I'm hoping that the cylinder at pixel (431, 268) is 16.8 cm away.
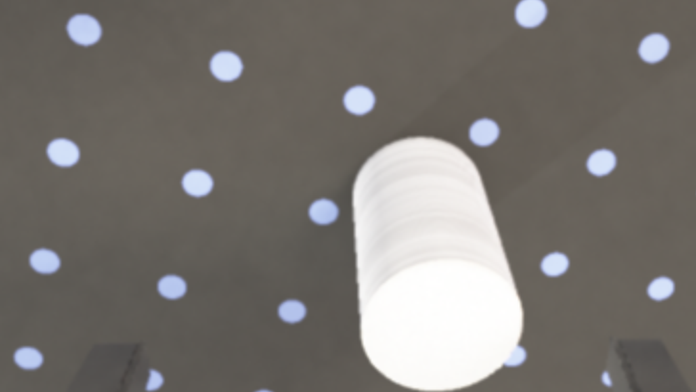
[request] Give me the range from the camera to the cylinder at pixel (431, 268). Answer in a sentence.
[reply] Along the camera's viewing axis, the cylinder at pixel (431, 268) is 15.1 cm out.
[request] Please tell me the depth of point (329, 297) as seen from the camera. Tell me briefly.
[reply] The camera depth at point (329, 297) is 21.2 cm.
